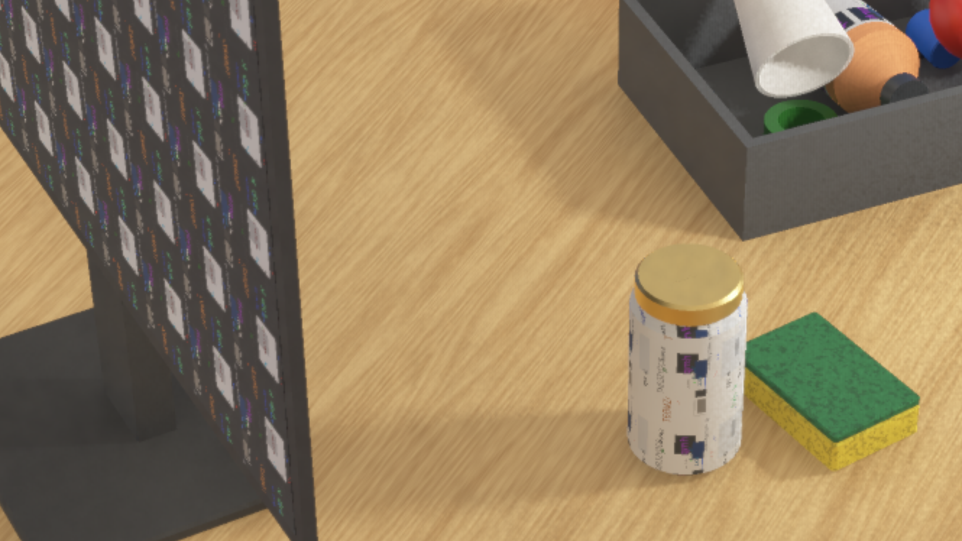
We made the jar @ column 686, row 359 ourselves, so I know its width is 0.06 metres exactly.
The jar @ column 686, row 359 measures 0.06 metres across.
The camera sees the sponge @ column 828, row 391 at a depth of 1.54 metres.
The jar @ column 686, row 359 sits 1.48 metres from the camera.
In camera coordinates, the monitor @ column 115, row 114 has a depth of 1.36 metres.
